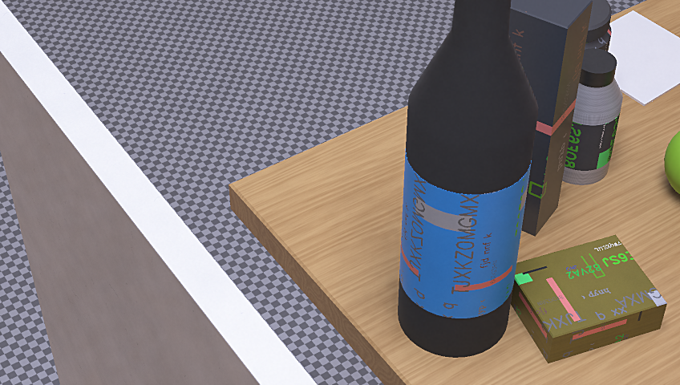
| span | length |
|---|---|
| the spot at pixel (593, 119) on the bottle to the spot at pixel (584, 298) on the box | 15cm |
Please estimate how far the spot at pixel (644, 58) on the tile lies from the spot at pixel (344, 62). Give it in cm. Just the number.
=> 159.5
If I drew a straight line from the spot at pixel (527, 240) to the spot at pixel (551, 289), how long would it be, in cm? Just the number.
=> 8
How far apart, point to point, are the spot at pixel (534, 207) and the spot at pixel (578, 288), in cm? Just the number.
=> 8.2
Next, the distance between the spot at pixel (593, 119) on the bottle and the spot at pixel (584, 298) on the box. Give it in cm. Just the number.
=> 15
